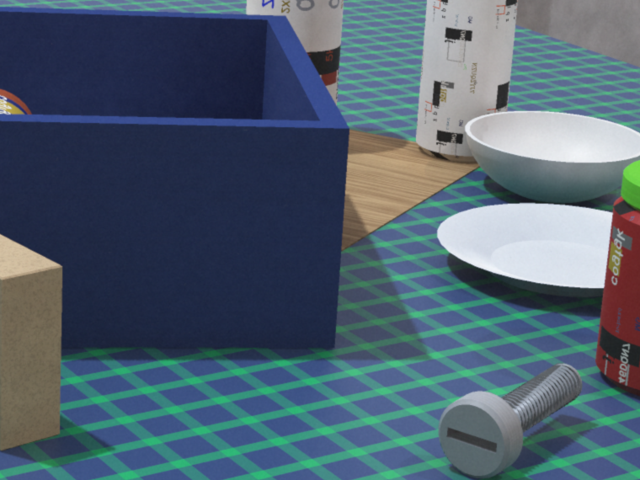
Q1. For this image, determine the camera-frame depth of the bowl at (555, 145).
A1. It's about 1338 mm away.

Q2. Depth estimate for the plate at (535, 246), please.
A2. I'd say 1170 mm.

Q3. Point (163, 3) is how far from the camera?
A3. Looks like 1788 mm.

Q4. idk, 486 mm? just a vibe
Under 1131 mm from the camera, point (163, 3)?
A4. no

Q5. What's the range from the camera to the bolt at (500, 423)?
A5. 849 mm.

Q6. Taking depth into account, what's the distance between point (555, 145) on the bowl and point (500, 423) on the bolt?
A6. About 519 mm.

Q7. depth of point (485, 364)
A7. Close to 995 mm.

